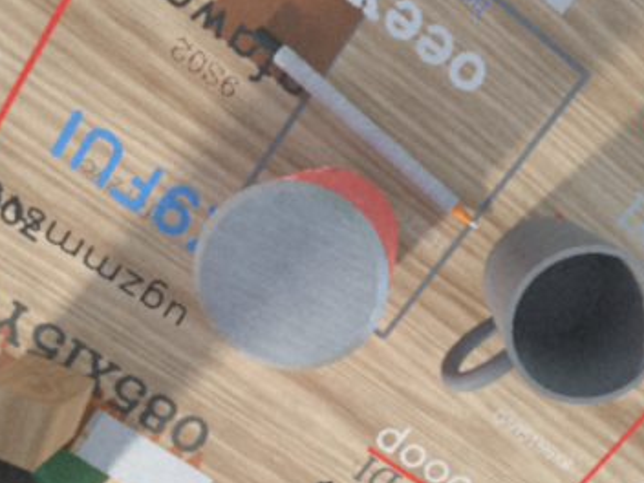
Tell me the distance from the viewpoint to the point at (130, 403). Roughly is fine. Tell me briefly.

Close to 37 cm.

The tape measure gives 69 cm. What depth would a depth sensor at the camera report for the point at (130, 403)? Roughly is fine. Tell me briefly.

69 cm.

